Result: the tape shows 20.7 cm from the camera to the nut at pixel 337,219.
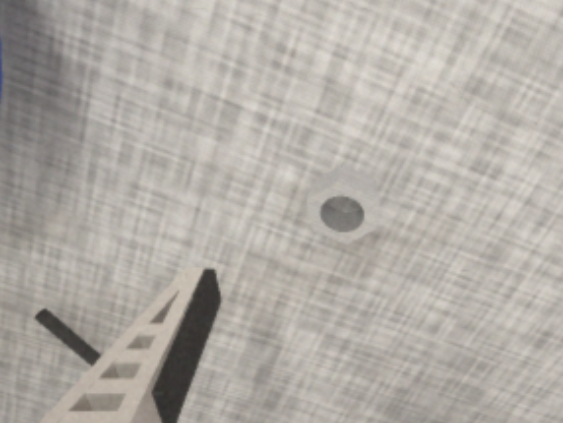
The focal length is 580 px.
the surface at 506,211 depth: 19.6 cm
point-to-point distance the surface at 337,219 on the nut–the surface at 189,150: 5.6 cm
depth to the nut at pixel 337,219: 20.7 cm
